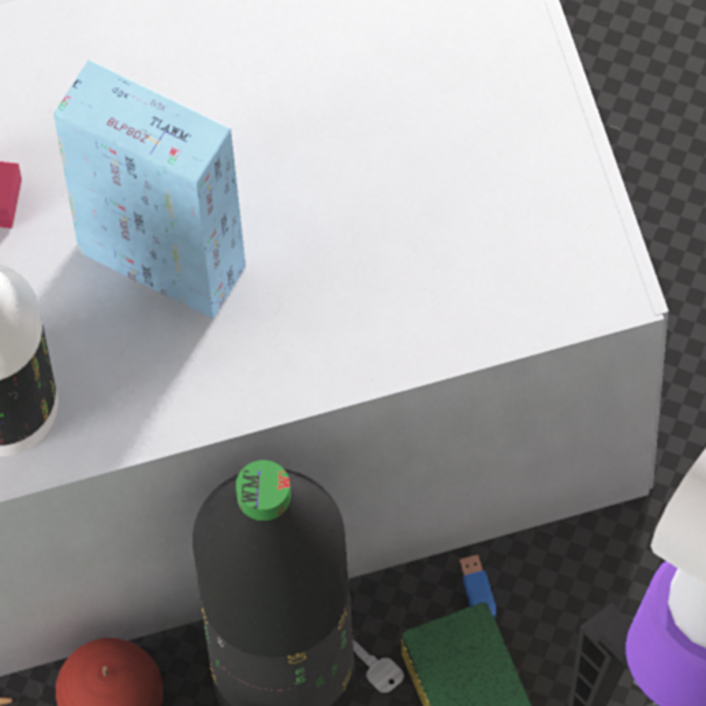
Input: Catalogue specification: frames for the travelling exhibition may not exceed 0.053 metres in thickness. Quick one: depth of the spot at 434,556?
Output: 2.9 metres
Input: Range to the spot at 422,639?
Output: 2.84 metres
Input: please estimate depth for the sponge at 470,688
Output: 2.82 metres
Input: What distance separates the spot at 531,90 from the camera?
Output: 2.74 metres
